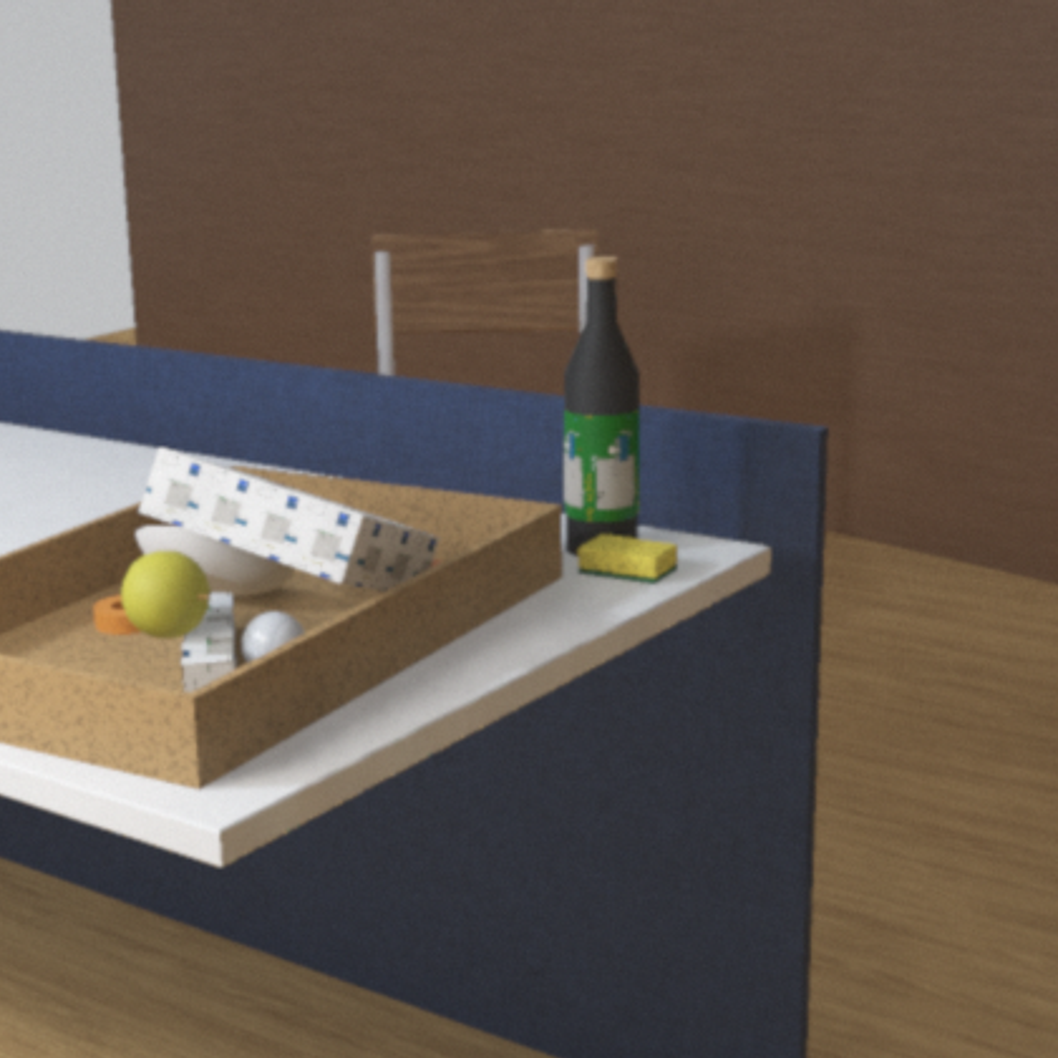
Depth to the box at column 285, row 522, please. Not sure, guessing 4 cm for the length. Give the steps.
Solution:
Physical span ≈ 26.0 cm
Edges: (149, 480), (423, 571)
Span in the image = √((423 - 149)² + (571 - 480)²) = 289 px
Focal length ≈ 2000 px
Distance = focal length × physical span / span in the image = 2000 × 26.0 / 289 = 179.9 cm
